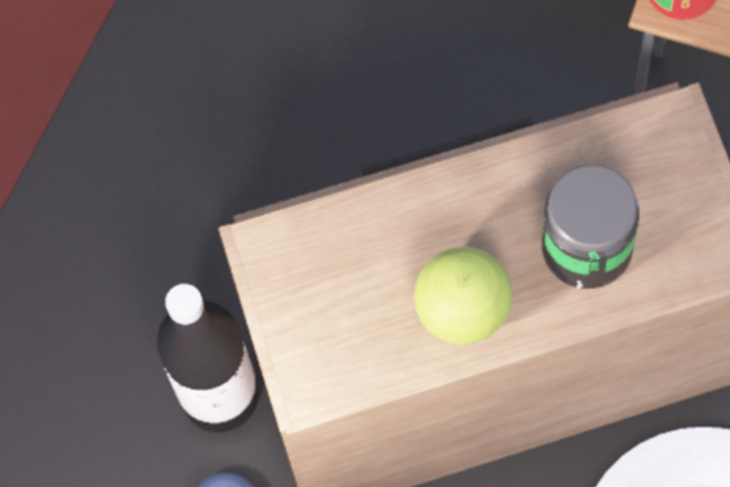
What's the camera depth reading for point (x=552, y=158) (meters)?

2.01

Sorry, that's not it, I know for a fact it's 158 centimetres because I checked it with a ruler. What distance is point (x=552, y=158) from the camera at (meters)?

1.58

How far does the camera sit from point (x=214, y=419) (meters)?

1.75

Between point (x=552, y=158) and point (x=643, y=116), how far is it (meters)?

0.07

